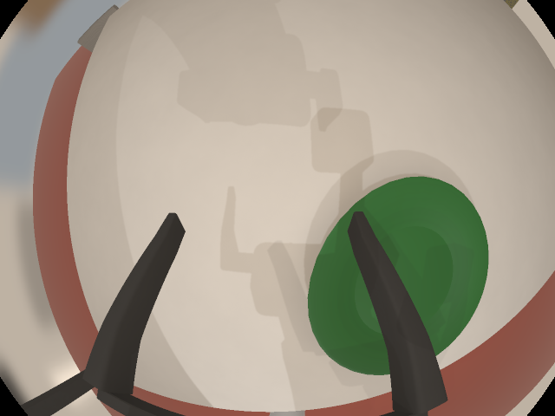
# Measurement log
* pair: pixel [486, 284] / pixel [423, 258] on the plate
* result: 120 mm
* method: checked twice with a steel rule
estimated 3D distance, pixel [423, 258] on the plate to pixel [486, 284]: 120 mm.
